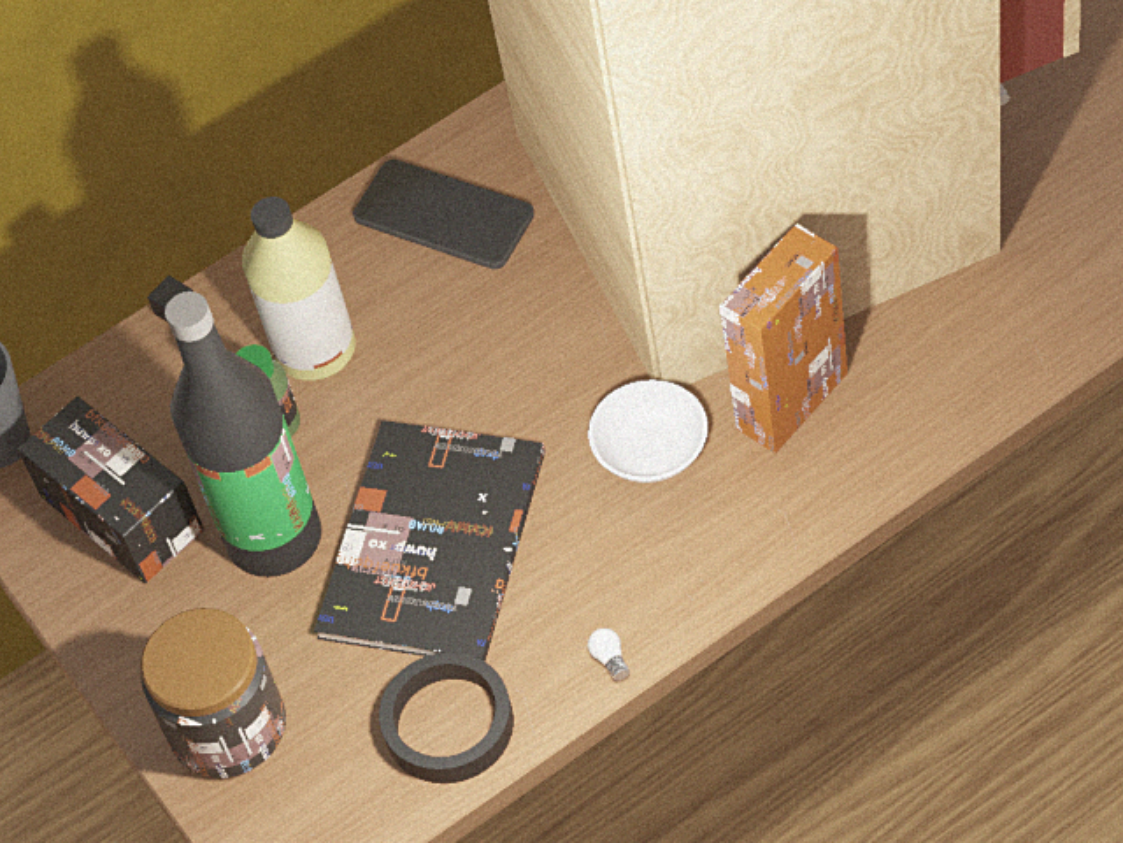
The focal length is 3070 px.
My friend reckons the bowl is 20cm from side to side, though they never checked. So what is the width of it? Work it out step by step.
Distance from the camera ≈ 235.6 cm
Edge pixels: (590, 432), (706, 432)
Apparent span = 706 - 590 = 116 px
Actual span = distance from the camera · apparent span / focal length = 235.6 · 116 / 3070 = 8.9 cm
